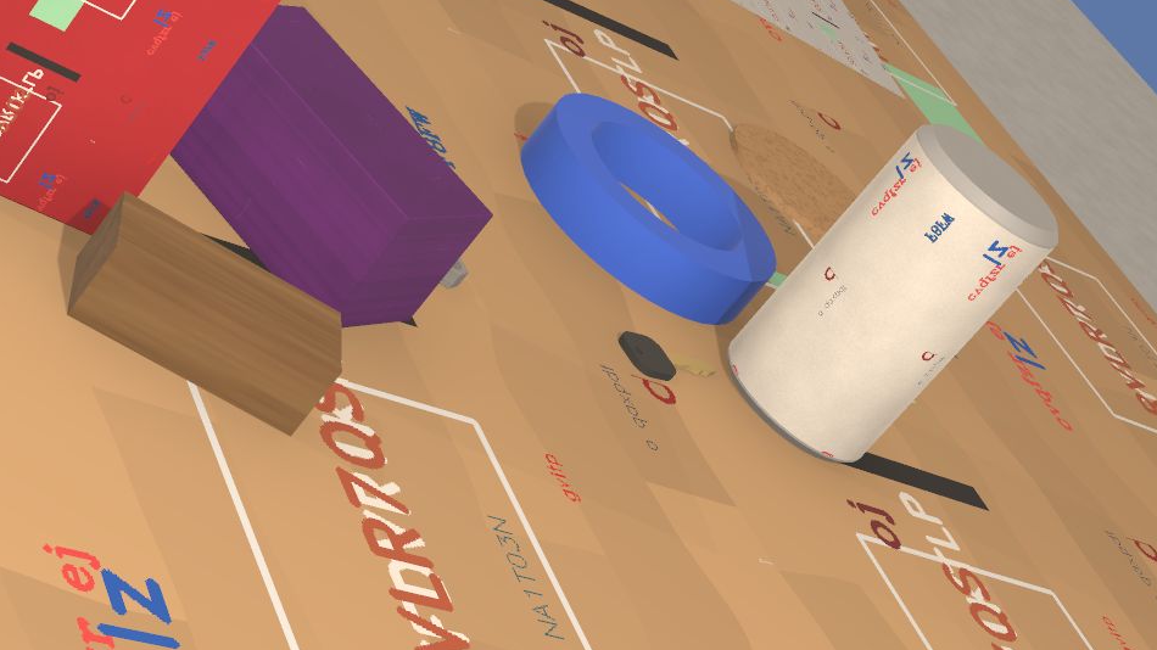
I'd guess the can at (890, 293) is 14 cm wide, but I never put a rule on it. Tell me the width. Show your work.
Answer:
Depth ≈ 91.1 cm
Edge pixels: (823, 236), (955, 354)
Apparent size = √((955 − 823)² + (354 − 236)²) = 177 px
Focal length ≈ 2450 px
Physical size = depth × apparent size ÷ focal length = 91.1 × 177 ÷ 2450 = 6.6 cm
